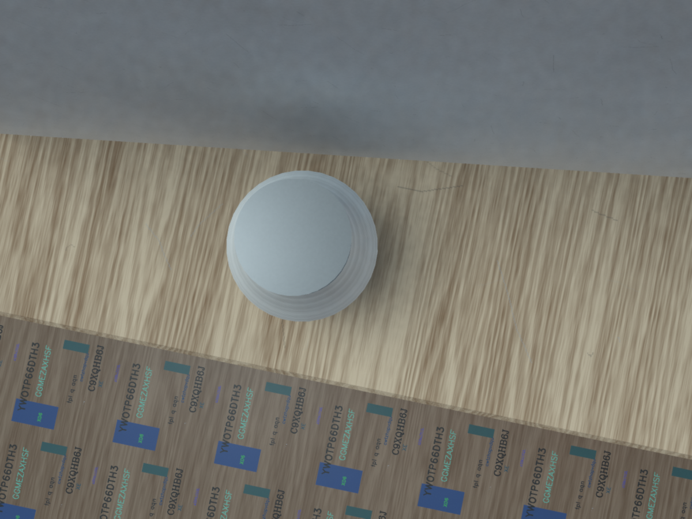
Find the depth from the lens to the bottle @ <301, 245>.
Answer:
~7.6 inches
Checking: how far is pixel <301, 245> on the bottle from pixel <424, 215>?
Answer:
~5.5 inches
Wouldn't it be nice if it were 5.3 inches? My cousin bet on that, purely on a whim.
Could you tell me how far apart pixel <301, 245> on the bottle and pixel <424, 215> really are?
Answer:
~5.5 inches
